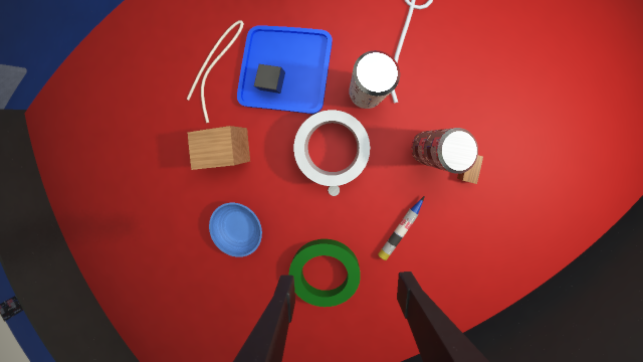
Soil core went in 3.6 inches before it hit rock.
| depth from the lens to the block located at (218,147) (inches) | 15 |
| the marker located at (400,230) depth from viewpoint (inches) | 17.4 |
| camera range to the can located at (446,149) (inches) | 12.1 |
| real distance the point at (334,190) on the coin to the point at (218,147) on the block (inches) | 7.3 |
